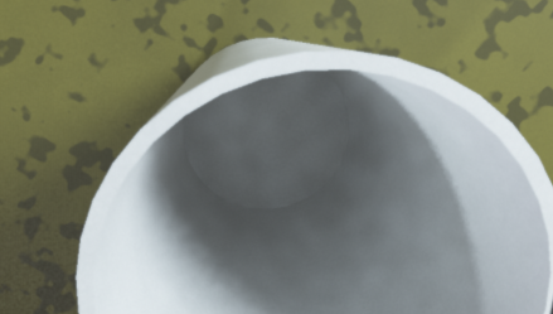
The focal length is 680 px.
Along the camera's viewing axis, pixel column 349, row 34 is 23cm out.
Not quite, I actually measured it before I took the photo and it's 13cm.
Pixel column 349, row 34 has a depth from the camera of 13cm.
